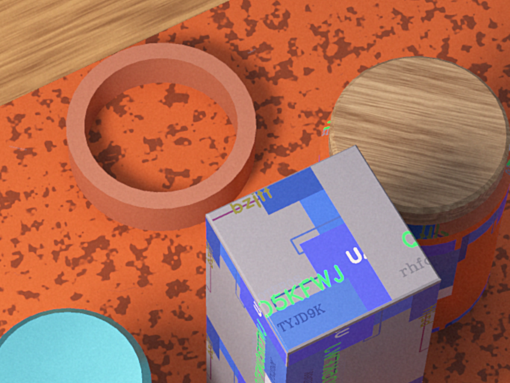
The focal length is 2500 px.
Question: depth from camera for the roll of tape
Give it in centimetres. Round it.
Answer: about 126 centimetres

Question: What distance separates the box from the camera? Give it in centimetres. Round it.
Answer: about 99 centimetres

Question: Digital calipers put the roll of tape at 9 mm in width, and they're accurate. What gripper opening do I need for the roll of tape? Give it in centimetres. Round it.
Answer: I think there's been a mix-up: it looks like 9 centimetres, not 9 mm.

